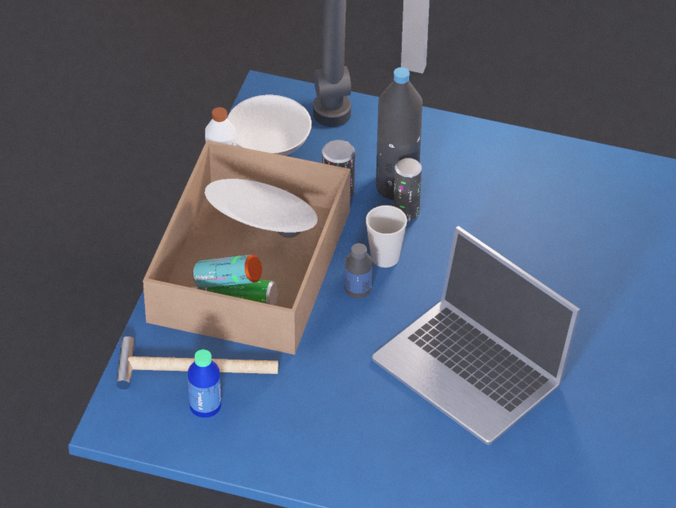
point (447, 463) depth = 14.1 ft
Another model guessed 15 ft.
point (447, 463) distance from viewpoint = 14.1 ft
